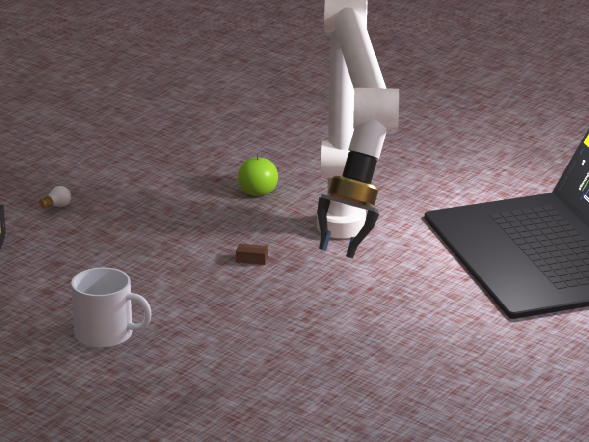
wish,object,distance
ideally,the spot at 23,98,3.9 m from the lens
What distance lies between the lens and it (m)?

About 3.66 m.

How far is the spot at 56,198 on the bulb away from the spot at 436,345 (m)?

About 0.74 m.

